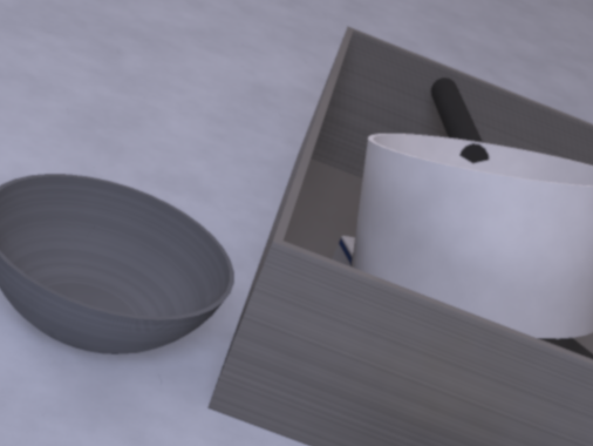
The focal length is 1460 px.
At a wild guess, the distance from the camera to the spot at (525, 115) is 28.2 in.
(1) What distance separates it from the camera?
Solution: ~46.6 in.
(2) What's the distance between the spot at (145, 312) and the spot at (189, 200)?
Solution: ~7.1 in.
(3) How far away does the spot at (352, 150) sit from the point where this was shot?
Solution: ~47.9 in.
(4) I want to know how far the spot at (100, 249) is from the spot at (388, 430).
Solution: ~9 in.
